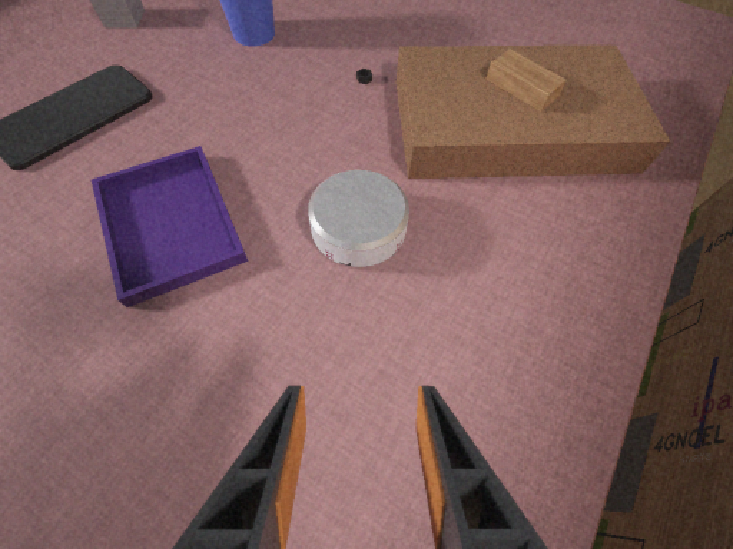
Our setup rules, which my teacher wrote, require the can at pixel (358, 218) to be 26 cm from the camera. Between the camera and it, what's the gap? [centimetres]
Relative to the camera, the can at pixel (358, 218) sits at a depth of 33.2 cm.
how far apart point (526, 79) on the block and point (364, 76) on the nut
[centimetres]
The Euclidean distance from point (526, 79) on the block to point (364, 76) on the nut measures 17.6 cm.
